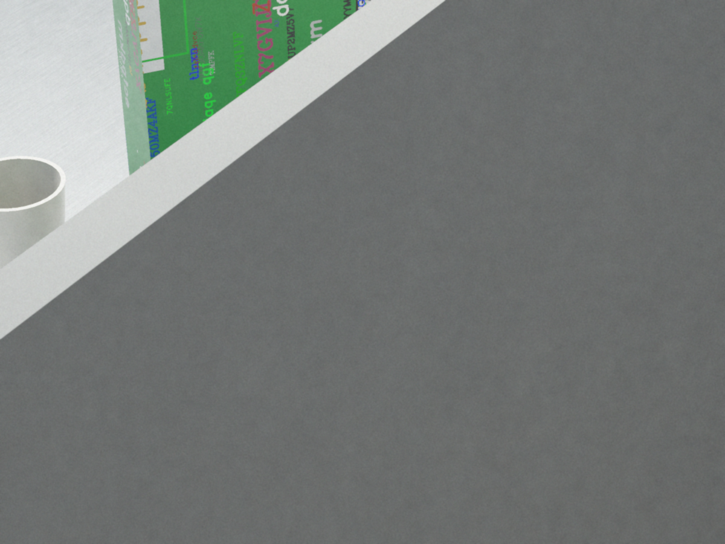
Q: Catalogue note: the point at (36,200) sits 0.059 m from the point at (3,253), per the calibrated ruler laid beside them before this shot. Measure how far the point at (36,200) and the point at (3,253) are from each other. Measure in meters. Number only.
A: 0.059
